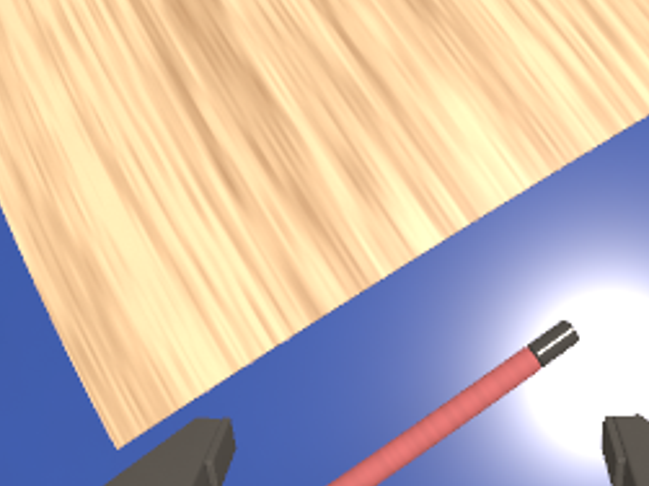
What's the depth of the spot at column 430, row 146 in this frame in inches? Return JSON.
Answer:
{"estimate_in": 10}
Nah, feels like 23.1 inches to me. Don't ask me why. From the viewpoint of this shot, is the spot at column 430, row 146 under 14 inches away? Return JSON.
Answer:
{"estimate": true}
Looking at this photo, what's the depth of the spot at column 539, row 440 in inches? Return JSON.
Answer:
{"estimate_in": 8.9}
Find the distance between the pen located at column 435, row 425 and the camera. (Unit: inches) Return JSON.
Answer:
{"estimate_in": 8.8}
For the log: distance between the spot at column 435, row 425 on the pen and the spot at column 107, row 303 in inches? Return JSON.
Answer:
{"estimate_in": 4.4}
